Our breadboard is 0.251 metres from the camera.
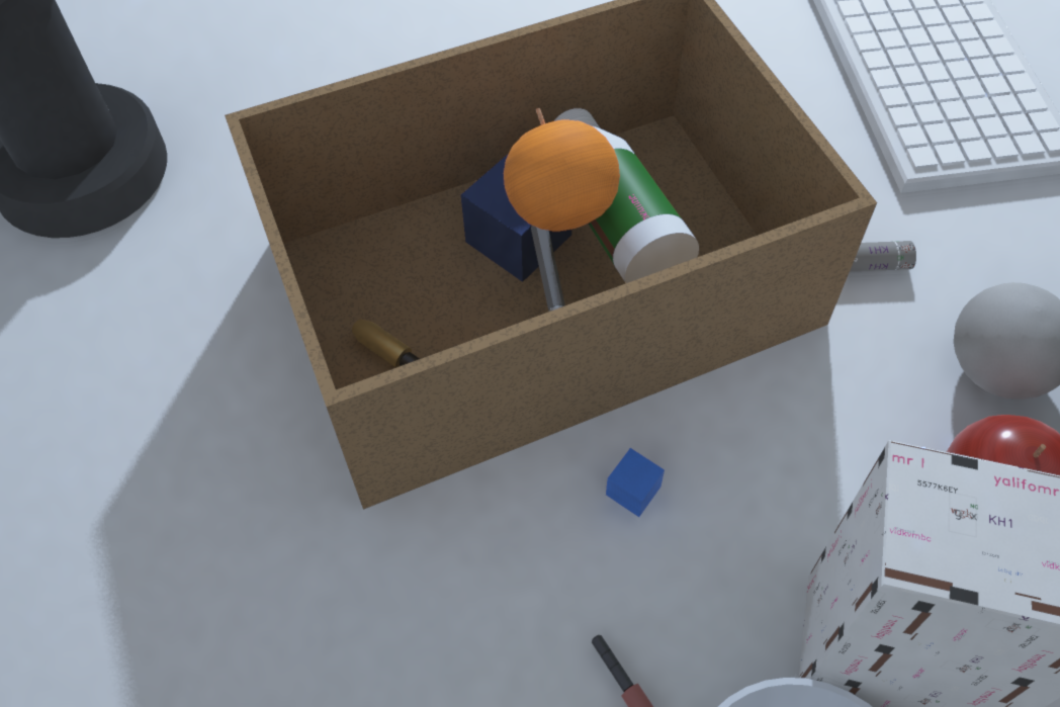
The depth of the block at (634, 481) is 0.562 metres.
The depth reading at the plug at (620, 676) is 0.516 metres.
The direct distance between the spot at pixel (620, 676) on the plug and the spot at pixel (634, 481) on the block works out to 0.098 metres.
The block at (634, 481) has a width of 0.025 metres.
